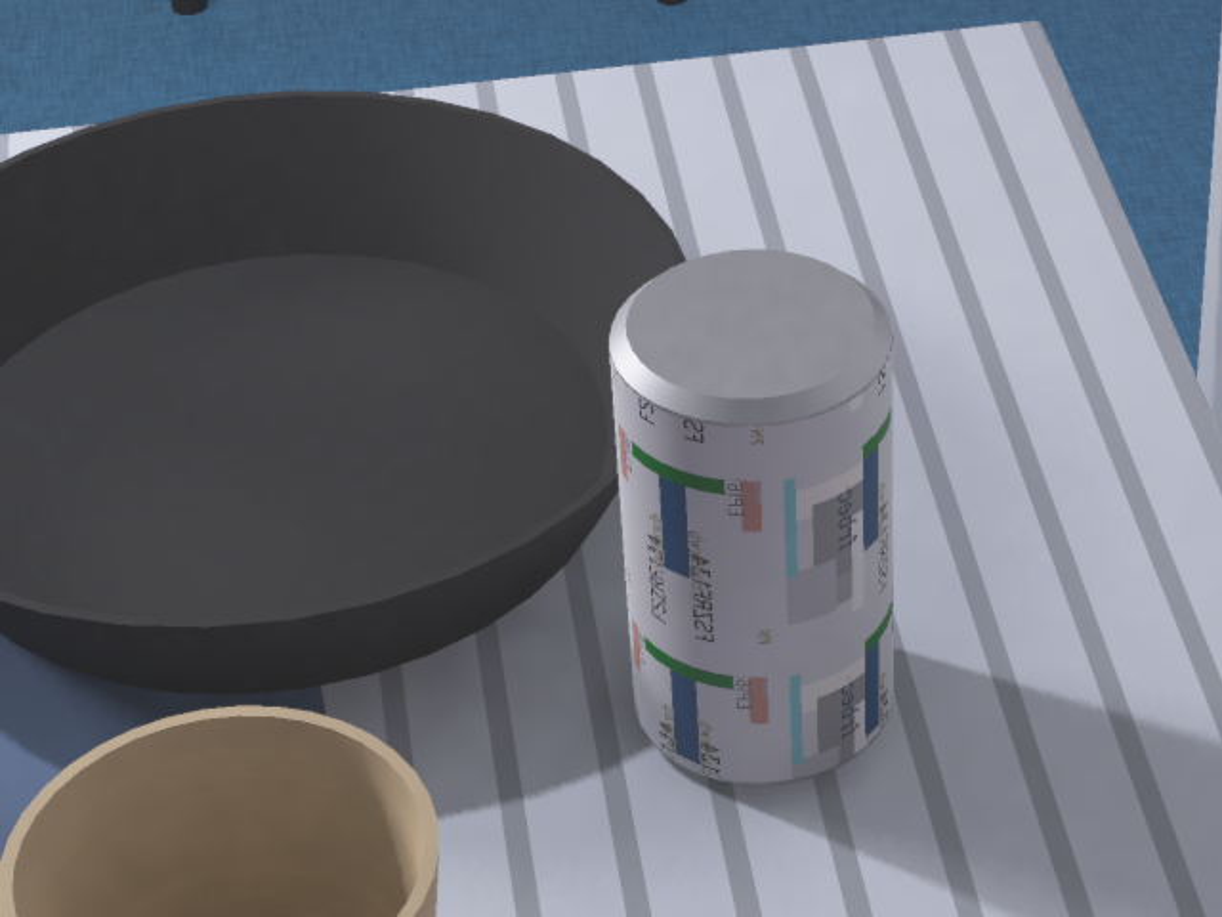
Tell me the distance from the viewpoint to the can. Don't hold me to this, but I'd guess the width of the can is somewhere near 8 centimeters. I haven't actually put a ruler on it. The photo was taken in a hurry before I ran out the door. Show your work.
Actual size ≈ 6.5 cm
Opposite edges: (621, 516), (892, 516)
Size in pixels = 892 - 621 = 271 px
Focal length ≈ 3300 px
Distance = focal length * actual size / size in pixels = 3300 * 6.5 / 271 = 79.2 cm
